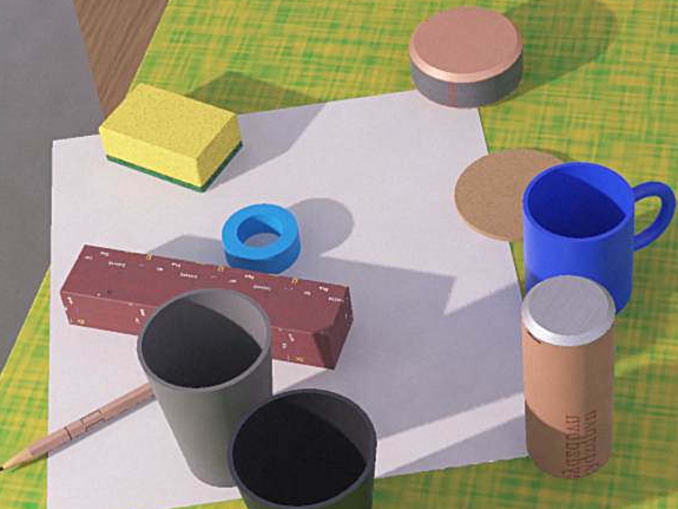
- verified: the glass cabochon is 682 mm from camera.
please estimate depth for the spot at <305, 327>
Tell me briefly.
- Its depth is about 1141 mm.
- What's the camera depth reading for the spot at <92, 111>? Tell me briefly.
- It's roughly 2165 mm from the lens.
